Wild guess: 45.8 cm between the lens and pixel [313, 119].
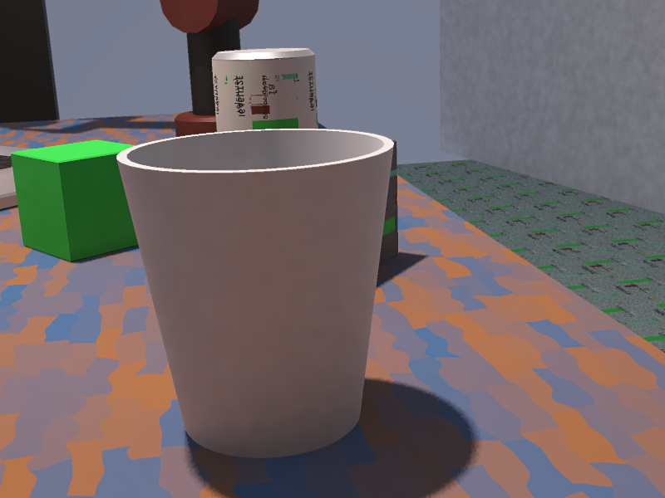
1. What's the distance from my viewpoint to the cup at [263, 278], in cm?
24 centimetres.
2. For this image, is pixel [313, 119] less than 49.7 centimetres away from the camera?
No.
